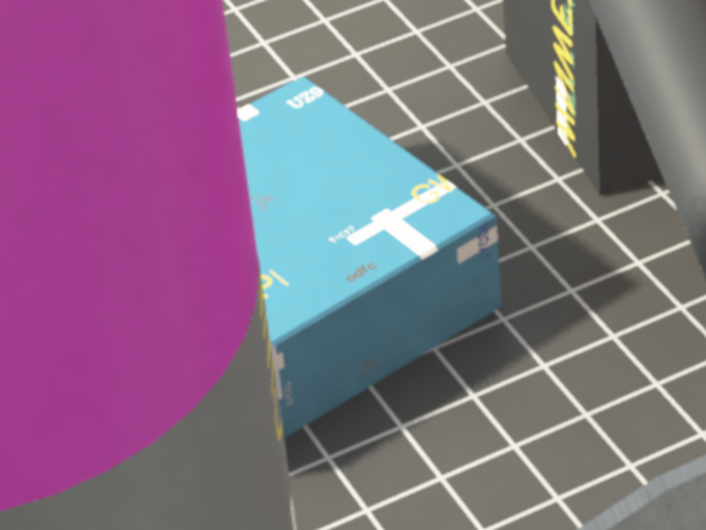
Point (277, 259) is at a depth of 554 mm.
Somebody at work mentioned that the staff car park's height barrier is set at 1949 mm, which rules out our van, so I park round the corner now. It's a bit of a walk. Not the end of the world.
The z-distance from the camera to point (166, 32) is 306 mm.
